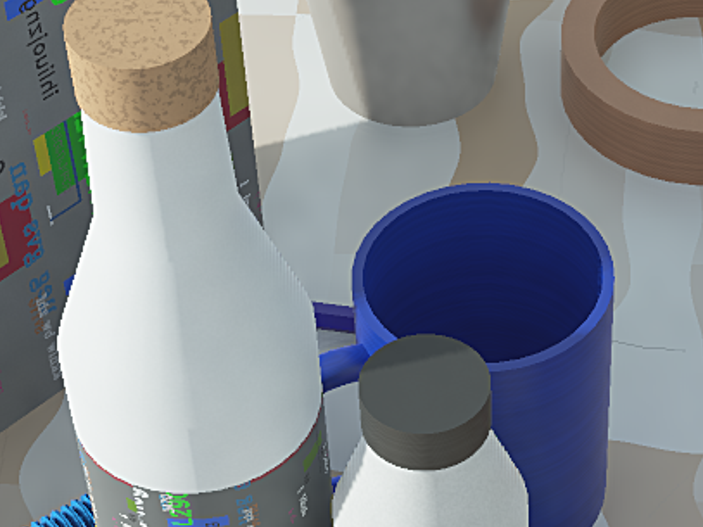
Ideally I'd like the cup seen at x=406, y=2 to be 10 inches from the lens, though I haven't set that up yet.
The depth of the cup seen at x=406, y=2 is 29.2 inches.
